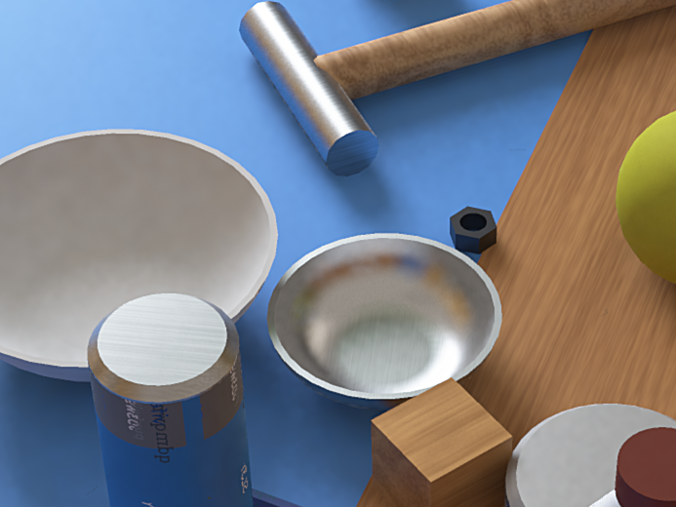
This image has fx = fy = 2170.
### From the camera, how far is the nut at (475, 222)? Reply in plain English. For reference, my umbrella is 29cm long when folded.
The camera is separated from the nut at (475, 222) by 98.8cm.

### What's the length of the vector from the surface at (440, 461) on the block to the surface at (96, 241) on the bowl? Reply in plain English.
The distance from the surface at (440, 461) on the block to the surface at (96, 241) on the bowl is 22.8cm.

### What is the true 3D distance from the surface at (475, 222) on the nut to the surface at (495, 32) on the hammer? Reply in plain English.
The straight-line distance between the surface at (475, 222) on the nut and the surface at (495, 32) on the hammer is 12.3cm.

